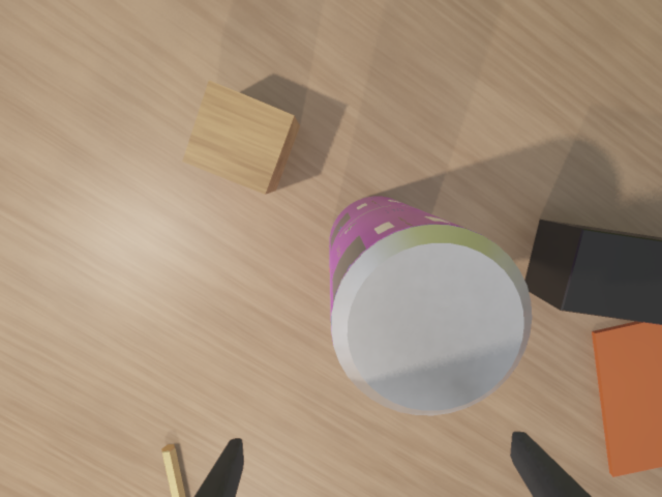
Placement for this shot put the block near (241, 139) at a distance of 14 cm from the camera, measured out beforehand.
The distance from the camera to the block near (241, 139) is 14 cm.
